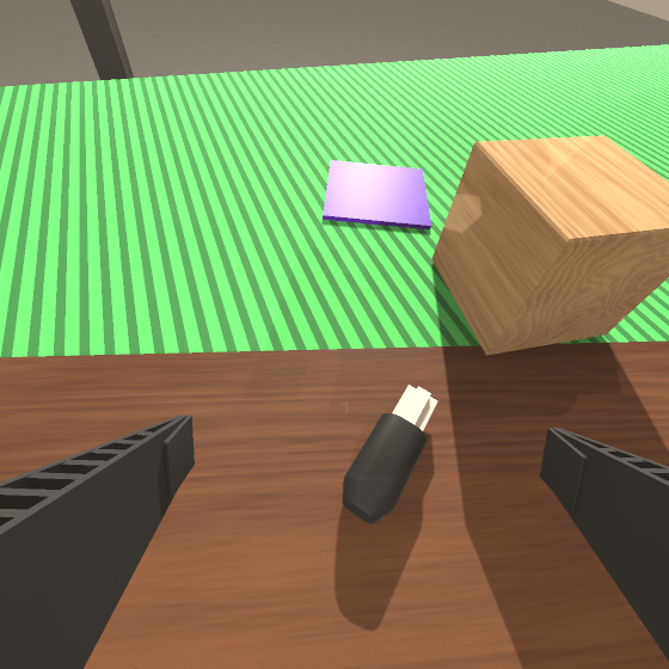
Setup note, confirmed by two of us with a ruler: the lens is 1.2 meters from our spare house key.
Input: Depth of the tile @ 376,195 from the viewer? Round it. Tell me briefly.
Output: The depth of the tile @ 376,195 is 0.22 meters.
